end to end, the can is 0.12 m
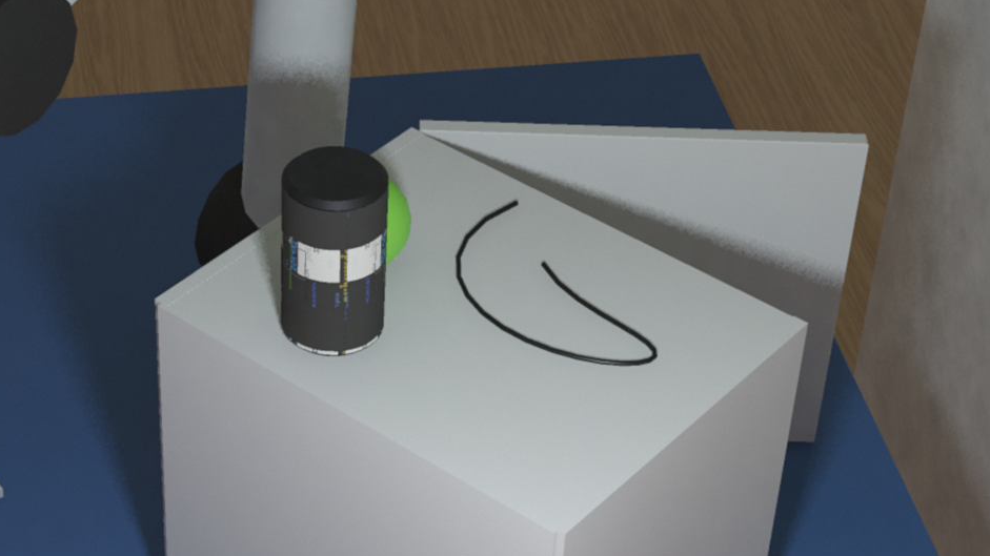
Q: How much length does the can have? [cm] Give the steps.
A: Actual span = 12.0 cm (given)
No estimate is needed, so the answer is 12.0 cm.
